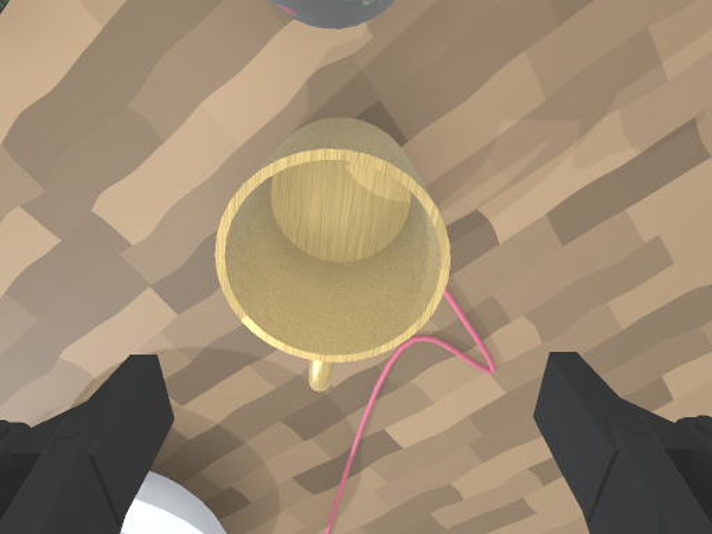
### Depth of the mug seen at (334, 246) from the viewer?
Its depth is about 21.4 centimetres.

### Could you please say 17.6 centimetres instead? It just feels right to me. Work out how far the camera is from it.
Its depth is about 21.4 centimetres.

